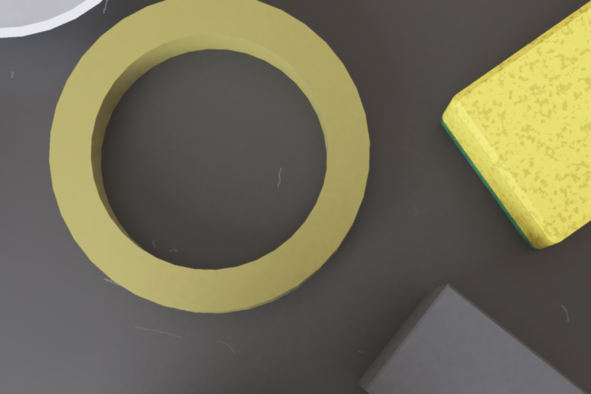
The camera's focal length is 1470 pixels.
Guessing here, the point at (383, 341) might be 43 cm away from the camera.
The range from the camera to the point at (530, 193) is 45.2 cm.
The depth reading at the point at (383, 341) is 48.8 cm.
